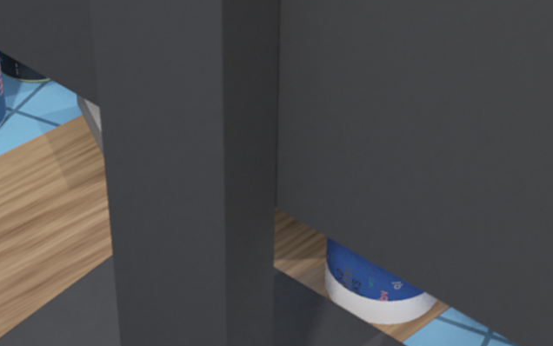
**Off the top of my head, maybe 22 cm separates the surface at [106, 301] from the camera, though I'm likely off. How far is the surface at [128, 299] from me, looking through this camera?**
46.3 cm

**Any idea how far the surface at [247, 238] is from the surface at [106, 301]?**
18.2 cm

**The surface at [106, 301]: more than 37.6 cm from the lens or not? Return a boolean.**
true

